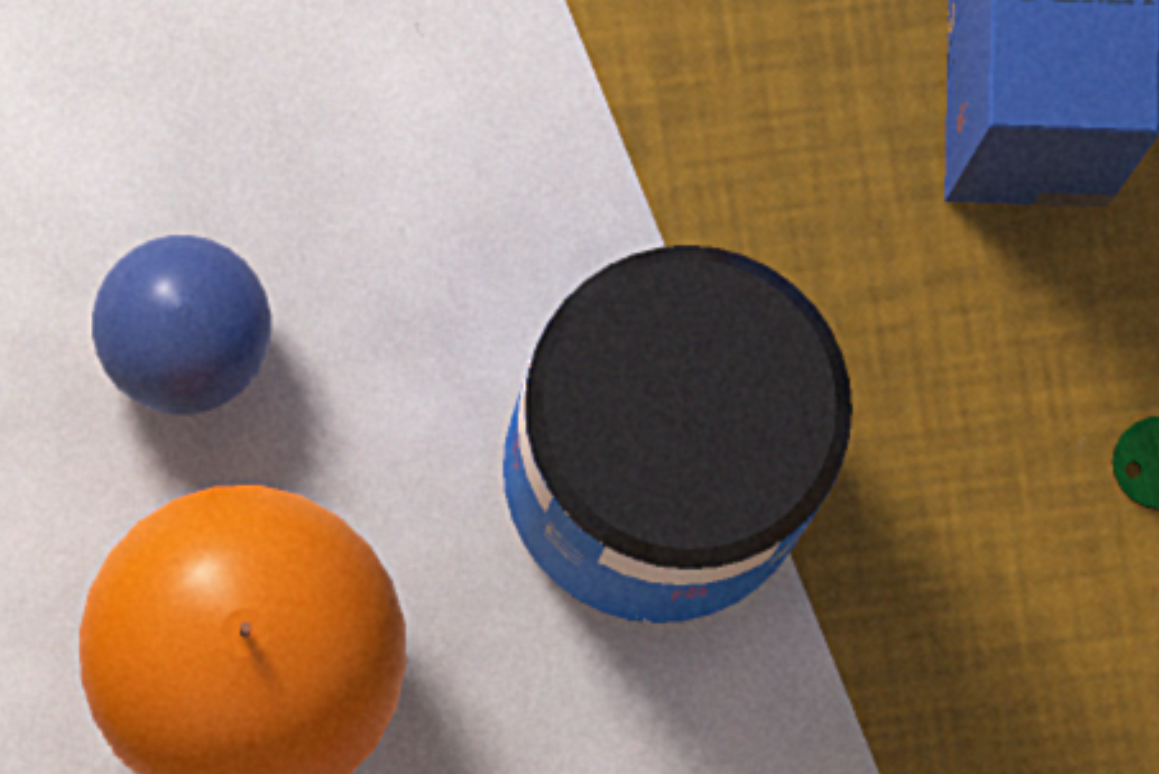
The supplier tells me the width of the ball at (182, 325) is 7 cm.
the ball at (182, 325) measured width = 7 cm
